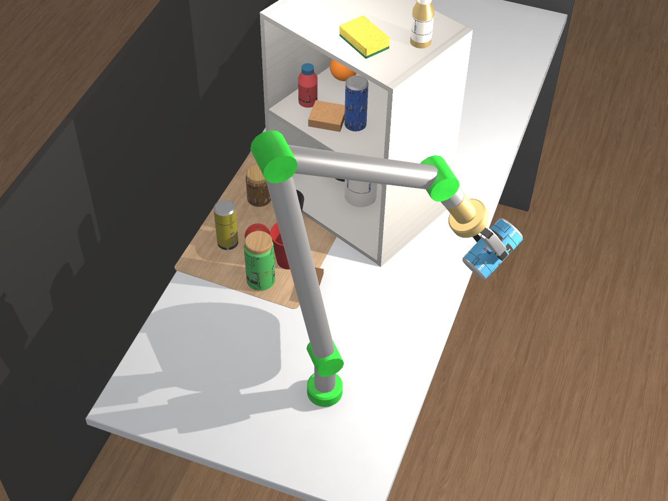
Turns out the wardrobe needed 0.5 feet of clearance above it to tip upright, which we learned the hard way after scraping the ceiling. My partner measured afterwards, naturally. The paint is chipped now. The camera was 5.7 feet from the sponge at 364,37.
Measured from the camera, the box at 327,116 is 6.4 feet away.
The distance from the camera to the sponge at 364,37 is 5.7 feet.
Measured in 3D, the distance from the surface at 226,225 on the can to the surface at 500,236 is 1.8 feet.
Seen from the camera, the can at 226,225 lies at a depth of 6.5 feet.
